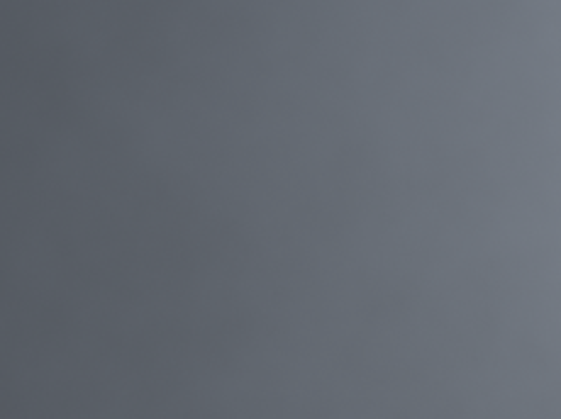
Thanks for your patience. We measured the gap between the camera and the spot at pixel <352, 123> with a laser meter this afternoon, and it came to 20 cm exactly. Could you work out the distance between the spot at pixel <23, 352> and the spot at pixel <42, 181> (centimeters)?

About 4 cm.

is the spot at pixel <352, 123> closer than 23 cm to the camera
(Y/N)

Y.

